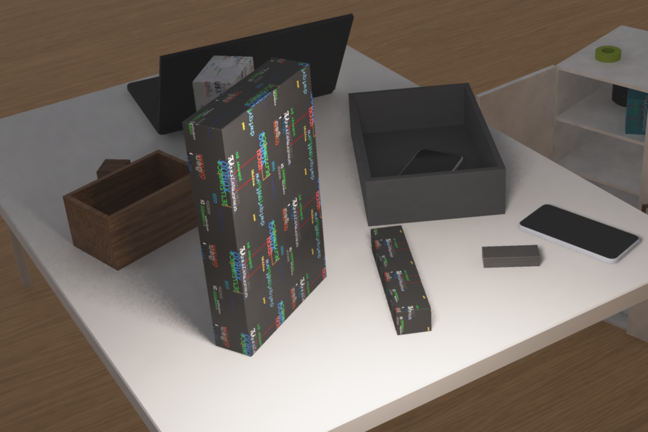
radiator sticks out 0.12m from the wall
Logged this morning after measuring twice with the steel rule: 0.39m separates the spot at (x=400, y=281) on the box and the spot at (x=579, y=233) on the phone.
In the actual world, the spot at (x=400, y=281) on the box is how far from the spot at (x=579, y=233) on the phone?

0.39m

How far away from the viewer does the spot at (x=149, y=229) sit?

2.09m

